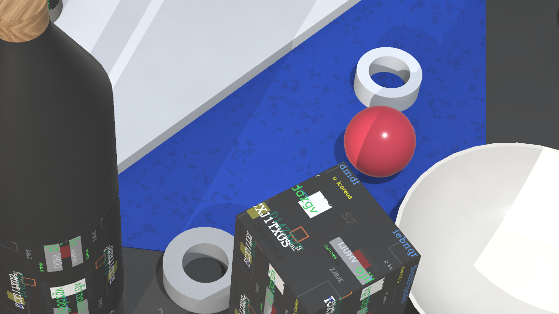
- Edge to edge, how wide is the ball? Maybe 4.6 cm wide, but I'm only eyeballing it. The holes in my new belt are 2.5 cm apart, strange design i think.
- 5.1 cm
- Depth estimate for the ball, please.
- 90.1 cm
